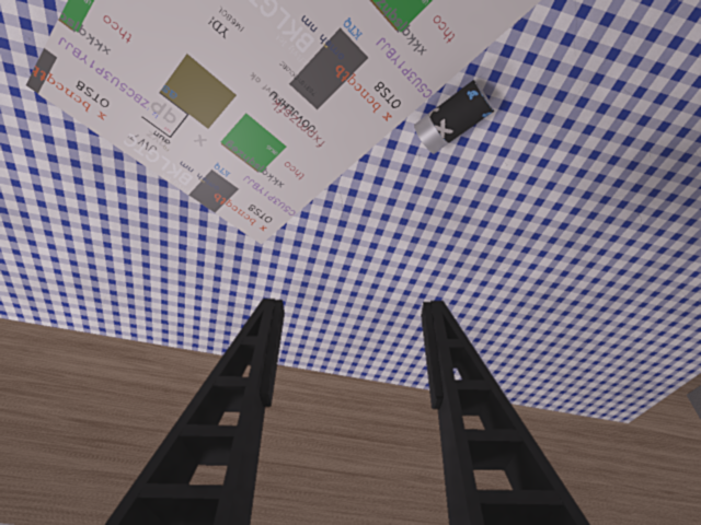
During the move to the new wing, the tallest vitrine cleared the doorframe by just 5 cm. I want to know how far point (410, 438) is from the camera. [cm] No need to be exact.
252 cm
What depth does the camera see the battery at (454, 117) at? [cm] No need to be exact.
31 cm
